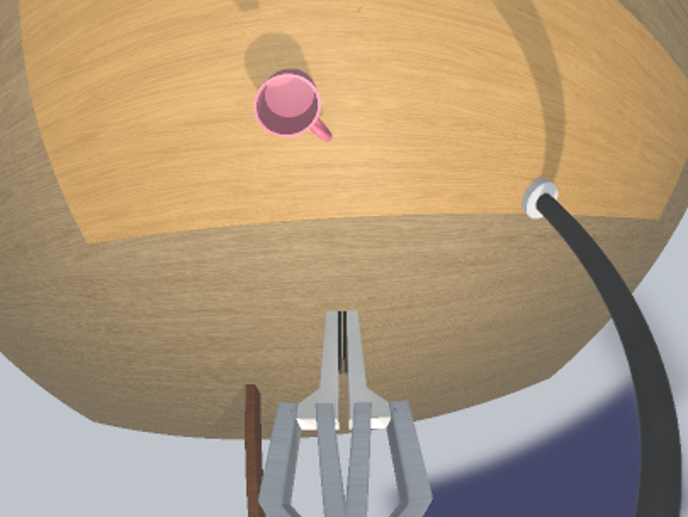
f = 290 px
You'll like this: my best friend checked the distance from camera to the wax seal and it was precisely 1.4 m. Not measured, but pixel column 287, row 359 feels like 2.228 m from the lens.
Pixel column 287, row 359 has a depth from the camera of 1.975 m.
